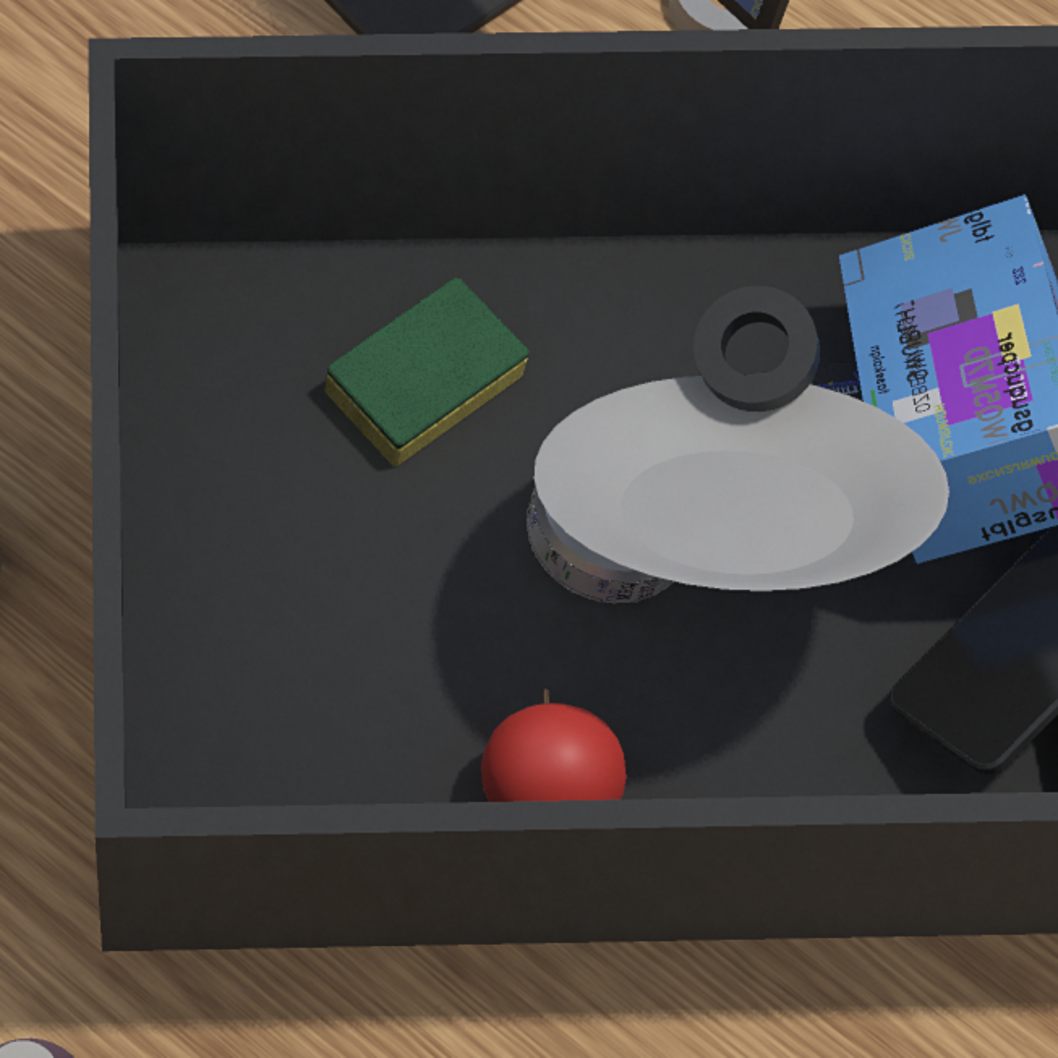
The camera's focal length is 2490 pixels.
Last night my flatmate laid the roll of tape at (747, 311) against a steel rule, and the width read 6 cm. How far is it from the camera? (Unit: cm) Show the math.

Real span ≈ 6.0 cm (your figure)
Endpoints: (702, 376), (812, 321)
Span in pixels = √((812 − 702)² + (376 − 321)²) = 123 px
Distance from the camera = focal length × real span ÷ span in pixels = 2490 × 6.0 ÷ 123 = 121.5 cm
